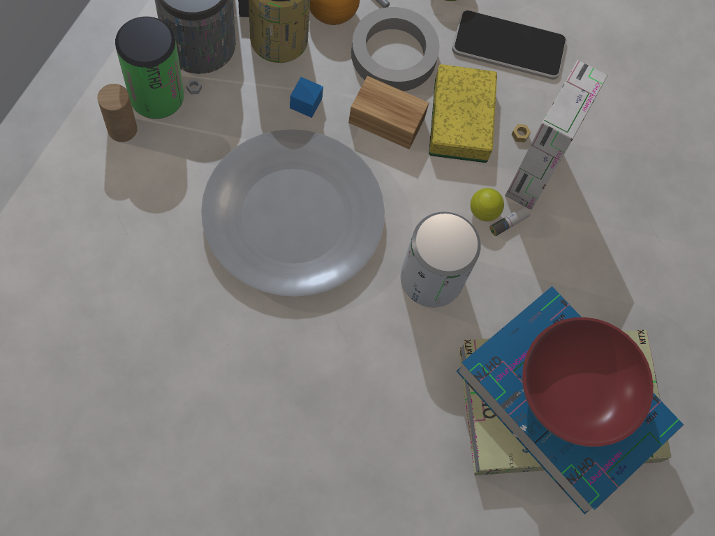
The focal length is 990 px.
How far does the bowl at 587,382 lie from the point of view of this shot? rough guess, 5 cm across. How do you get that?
Actual size: about 13.2 cm
Edges: (522, 382), (652, 382)
Apparent size = 652 - 522 = 130 px
Depth = focal length * actual size / apparent size = 990 * 13.2 / 130 = 100.5 cm
